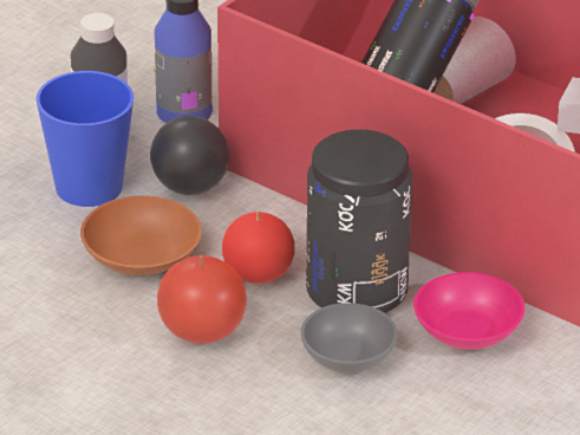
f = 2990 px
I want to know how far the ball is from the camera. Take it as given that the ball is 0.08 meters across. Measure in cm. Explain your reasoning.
Real size = 8.0 cm (as stated)
Edge pixels: (150, 155), (228, 155)
Apparent size = 228 - 150 = 78 px
Depth = focal length × real size / apparent size = 2990 × 8.0 / 78 = 306.7 cm
